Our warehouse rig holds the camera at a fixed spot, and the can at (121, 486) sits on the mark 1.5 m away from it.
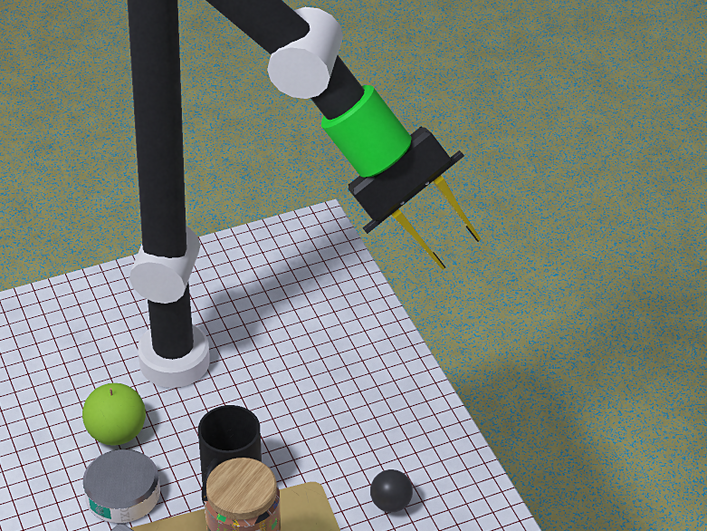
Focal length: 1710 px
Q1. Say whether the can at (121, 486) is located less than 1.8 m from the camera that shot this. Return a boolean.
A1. true

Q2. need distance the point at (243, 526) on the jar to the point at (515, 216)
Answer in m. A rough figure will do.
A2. 1.4

